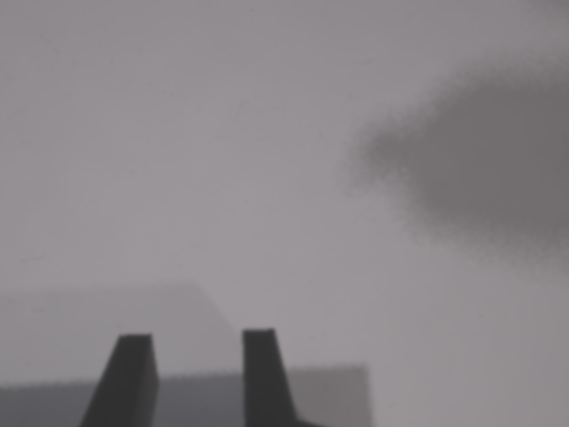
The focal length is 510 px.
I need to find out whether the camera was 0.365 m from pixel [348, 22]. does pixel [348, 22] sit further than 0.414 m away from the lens no
